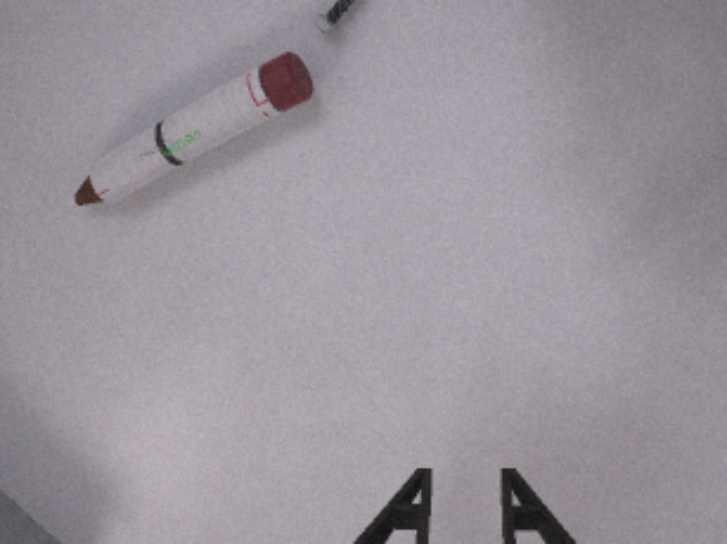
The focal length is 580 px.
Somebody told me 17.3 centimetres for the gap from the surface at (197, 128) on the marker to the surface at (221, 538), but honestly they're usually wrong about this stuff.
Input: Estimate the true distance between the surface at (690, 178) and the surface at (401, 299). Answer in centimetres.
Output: 9.2 centimetres
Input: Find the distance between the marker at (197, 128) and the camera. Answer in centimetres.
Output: 14.9 centimetres
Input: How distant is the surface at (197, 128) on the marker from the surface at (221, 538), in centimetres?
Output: 18.6 centimetres
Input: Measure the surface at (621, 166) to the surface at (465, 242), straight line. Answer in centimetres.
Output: 4.9 centimetres
